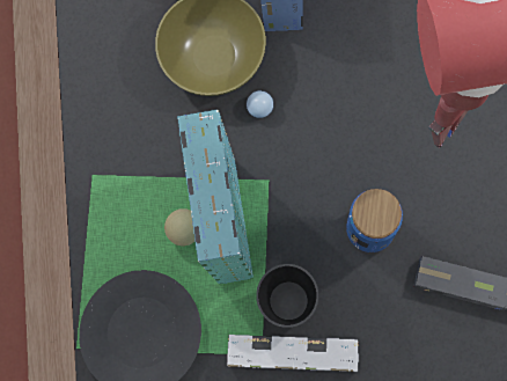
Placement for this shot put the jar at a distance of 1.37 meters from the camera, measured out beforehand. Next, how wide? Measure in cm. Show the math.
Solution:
Depth = 137.0 cm (from the question)
Edge pixels: (351, 209), (396, 232)
Apparent size = sqrt((396 - 351)^2 + (232 - 209)^2) = 51 px
Focal length: about 970 px
True size = depth * apparent size / focal length = 137.0 * 51 / 970 = 7.2 cm
